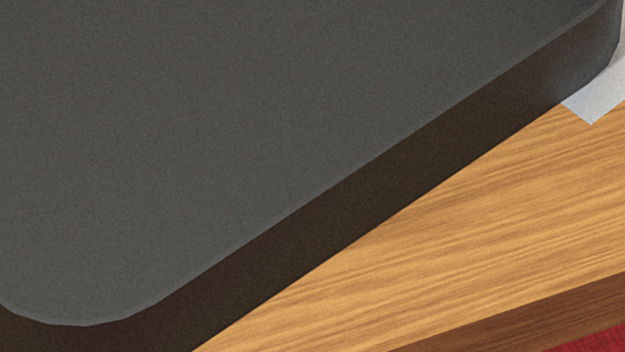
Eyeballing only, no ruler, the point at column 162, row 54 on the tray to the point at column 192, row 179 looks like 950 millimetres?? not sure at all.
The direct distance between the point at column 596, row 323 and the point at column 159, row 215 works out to 136 millimetres.
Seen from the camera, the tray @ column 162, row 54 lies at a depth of 1166 millimetres.
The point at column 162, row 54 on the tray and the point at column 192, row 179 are 53 millimetres apart.
